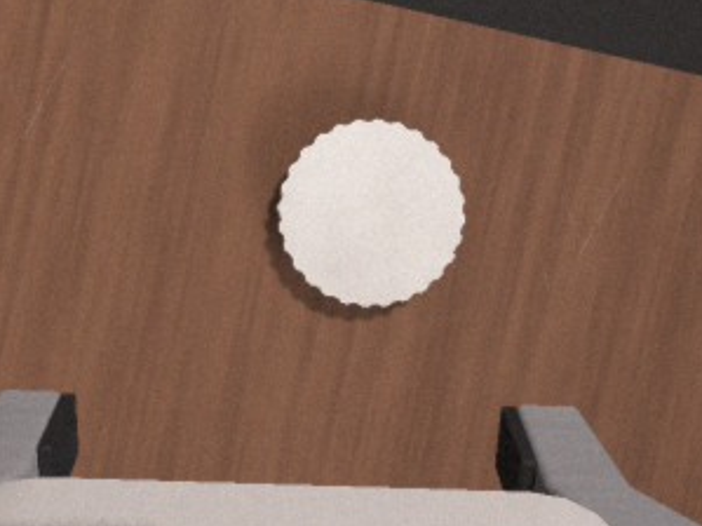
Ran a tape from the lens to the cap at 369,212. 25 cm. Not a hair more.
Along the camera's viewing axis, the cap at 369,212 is 25 cm out.
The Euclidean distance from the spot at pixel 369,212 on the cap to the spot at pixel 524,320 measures 5.2 cm.
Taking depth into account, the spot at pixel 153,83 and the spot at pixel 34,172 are 3.7 cm apart.
